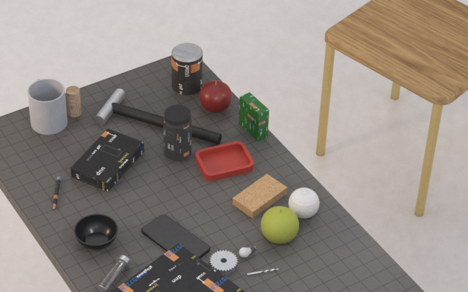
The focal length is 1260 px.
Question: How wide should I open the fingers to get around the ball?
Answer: 0.06 m.

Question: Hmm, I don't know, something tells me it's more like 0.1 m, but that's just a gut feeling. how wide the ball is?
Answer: 0.06 m.

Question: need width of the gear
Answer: 0.06 m.

